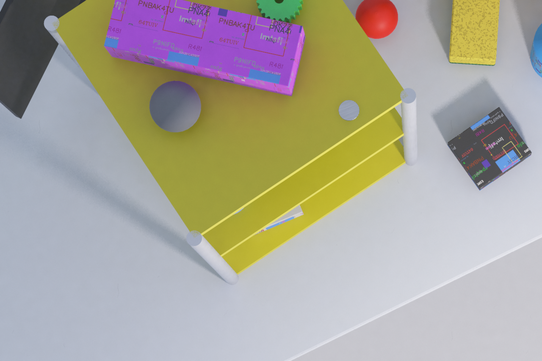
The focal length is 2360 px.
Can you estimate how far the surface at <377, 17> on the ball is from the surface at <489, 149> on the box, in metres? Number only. 0.23
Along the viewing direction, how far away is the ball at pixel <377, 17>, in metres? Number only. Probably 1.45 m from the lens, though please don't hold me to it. 3.1
